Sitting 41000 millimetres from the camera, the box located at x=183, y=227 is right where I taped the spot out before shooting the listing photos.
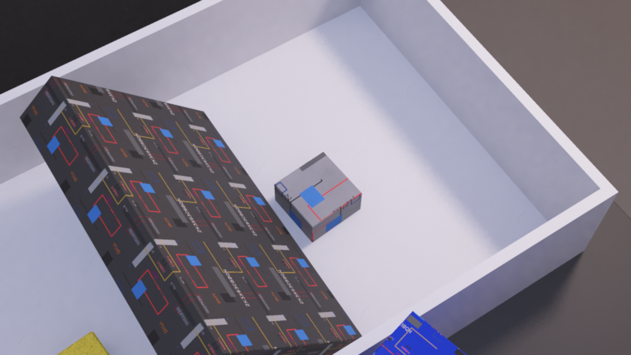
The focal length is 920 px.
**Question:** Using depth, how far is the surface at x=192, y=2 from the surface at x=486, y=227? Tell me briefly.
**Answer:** About 735 millimetres, straight-line.

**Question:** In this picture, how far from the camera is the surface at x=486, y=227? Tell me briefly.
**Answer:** That's 943 millimetres.

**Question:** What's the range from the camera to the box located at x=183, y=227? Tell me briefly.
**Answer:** 41000 millimetres can't be right. It looks like about 766 millimetres.

